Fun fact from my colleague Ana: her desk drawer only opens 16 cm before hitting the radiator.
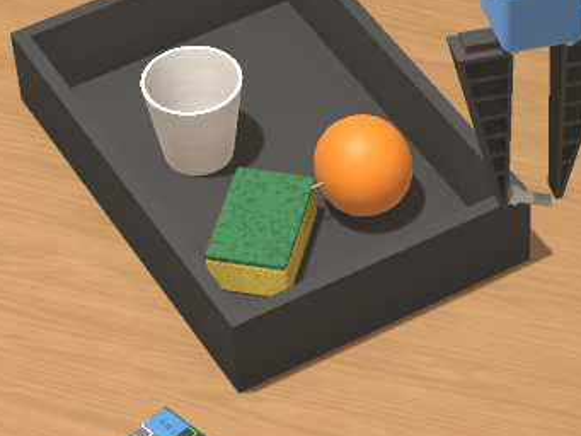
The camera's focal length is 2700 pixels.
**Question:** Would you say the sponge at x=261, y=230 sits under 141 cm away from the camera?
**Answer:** No

